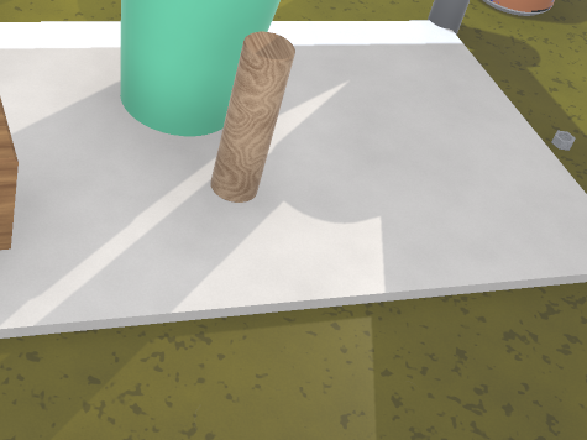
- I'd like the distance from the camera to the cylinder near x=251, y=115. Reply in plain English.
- 42.8 centimetres.
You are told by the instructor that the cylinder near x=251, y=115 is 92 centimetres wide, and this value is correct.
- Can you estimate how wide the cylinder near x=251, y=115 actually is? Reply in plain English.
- I think there's been a mix-up: it looks like 2.1 centimetres, not 92 centimetres.
